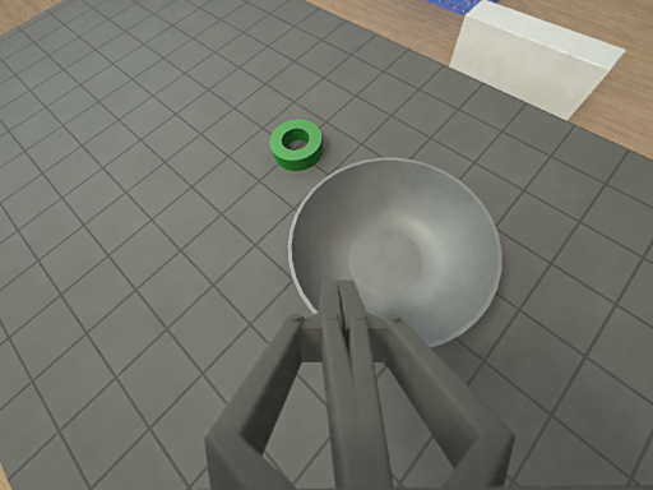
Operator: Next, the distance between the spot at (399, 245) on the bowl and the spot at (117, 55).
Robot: about 0.519 m
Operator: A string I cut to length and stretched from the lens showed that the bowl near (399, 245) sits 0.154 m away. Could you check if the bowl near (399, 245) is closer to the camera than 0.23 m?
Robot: yes
